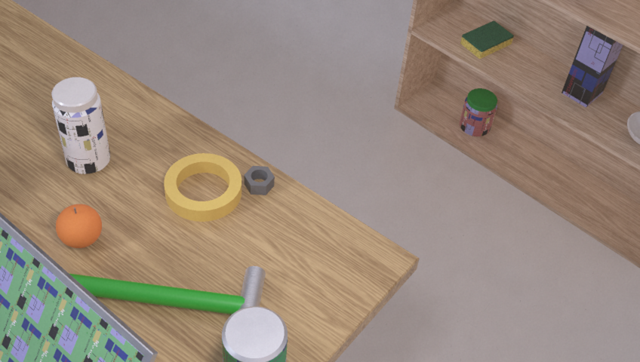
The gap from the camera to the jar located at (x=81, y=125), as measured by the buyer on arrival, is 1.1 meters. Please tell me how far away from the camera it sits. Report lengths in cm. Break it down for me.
Depth ≈ 110.0 cm, as given
So the depth is 110.0 cm.
